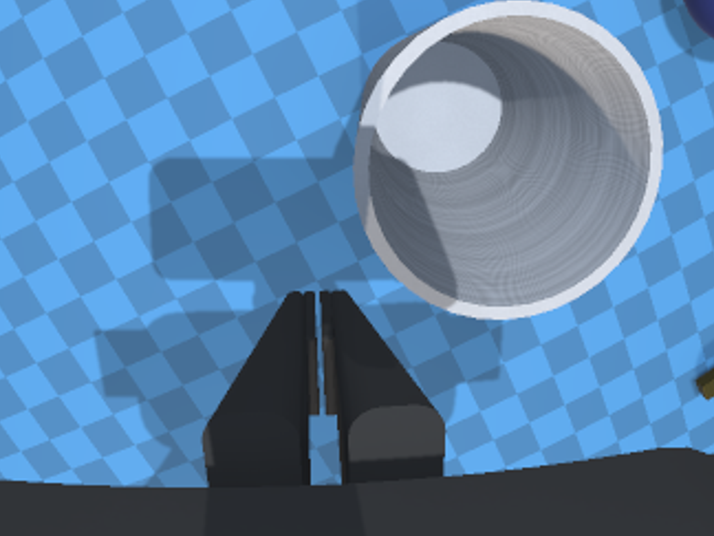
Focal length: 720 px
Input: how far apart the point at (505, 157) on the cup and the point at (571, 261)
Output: 0.059 m
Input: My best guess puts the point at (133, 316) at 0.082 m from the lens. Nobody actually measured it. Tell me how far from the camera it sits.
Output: 0.237 m
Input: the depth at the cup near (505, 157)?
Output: 0.209 m
